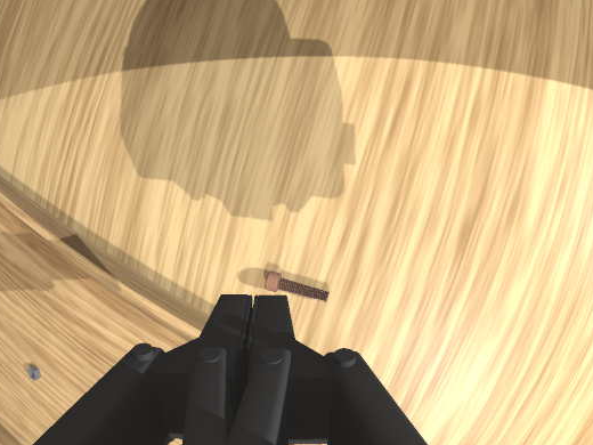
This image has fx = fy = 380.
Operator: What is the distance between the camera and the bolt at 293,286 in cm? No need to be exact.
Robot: 17 centimeters
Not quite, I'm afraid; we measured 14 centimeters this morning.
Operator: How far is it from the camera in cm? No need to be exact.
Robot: 14 centimeters
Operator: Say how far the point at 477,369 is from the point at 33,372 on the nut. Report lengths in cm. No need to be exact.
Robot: 23 centimeters
